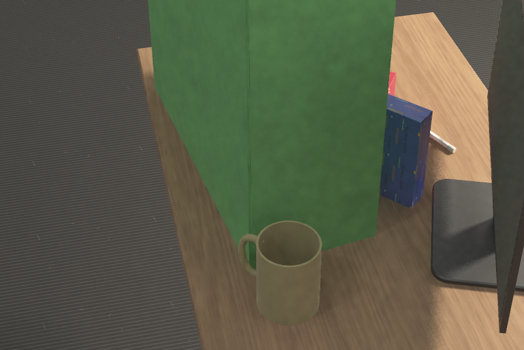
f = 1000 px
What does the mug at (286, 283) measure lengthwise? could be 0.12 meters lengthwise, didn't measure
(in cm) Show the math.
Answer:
Distance: about 135.9 cm
Edges: (271, 224), (306, 320)
Apparent size = sqrt((306 - 271)^2 + (320 - 224)^2) = 102 px
Real size = distance * apparent size / focal length = 135.9 * 102 / 1000 = 13.9 cm
